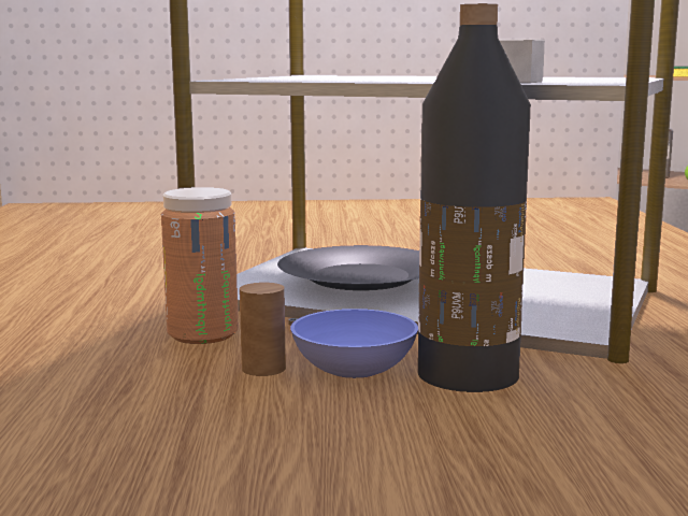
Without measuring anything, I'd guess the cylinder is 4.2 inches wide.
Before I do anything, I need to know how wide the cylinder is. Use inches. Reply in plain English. Around 1.5 inches across.
